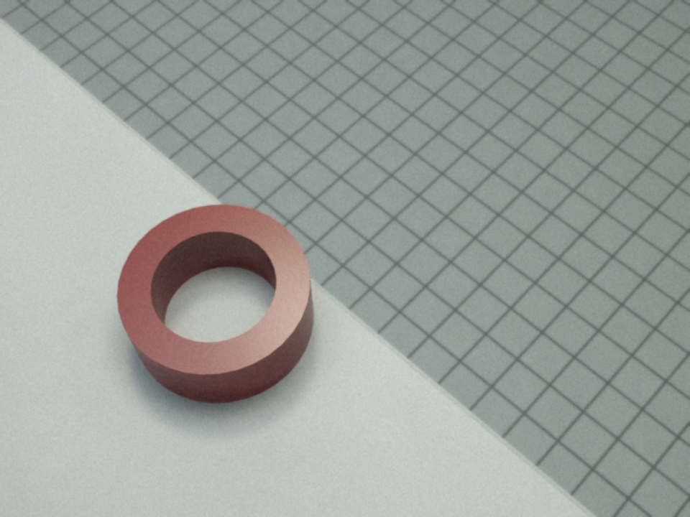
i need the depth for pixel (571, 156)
~1.281 m
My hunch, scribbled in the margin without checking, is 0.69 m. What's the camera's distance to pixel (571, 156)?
~1.281 m
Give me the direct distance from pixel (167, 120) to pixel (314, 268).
~0.323 m
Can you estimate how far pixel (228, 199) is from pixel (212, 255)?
~1.012 m
